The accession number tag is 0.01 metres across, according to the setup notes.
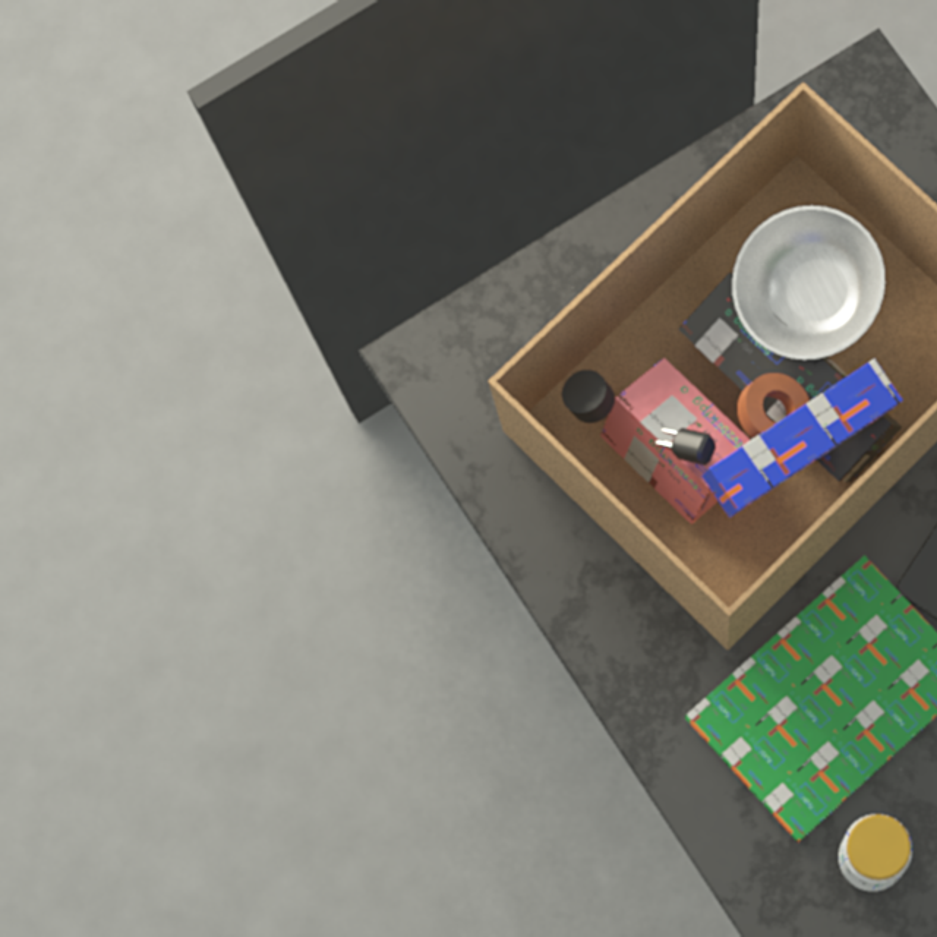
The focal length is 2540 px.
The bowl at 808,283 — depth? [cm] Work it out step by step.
True size ~ 13.8 cm
Edge pixels: (732, 282), (883, 282)
Size in pixels = 883 - 732 = 151 px
Distance from the camera = focal length * true size / size in pixels = 2540 * 13.8 / 151 = 232.1 cm
